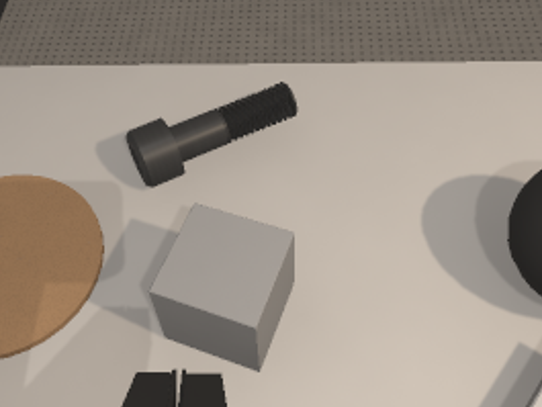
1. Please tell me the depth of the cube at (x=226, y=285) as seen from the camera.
0.256 metres
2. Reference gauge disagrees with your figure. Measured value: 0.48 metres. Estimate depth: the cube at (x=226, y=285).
0.48 metres
